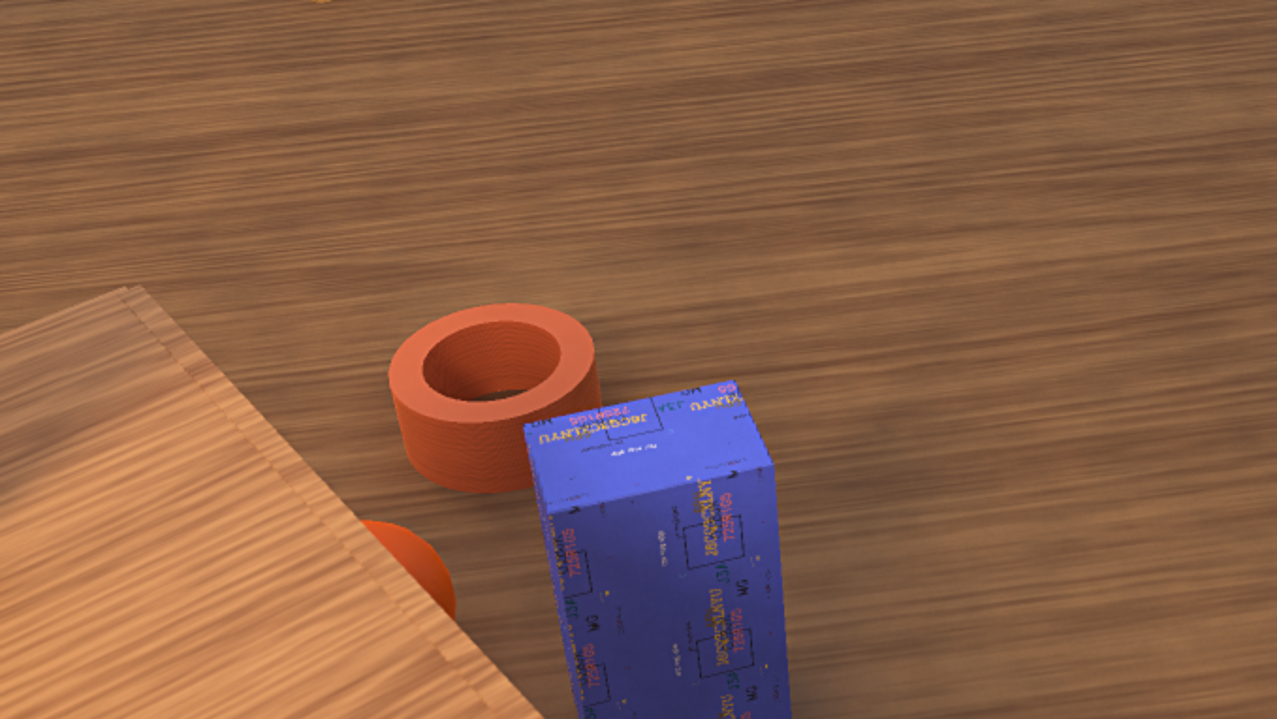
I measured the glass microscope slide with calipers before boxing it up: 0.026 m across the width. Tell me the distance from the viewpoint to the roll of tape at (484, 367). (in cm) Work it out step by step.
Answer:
Real size ≈ 10.8 cm
Endpoints: (397, 415), (597, 381)
Size in pixels = √((597 - 397)² + (415 - 381)²) = 203 px
Focal length ≈ 1690 px
Depth = focal length × real size / size in pixels = 1690 × 10.8 / 203 = 89.9 cm
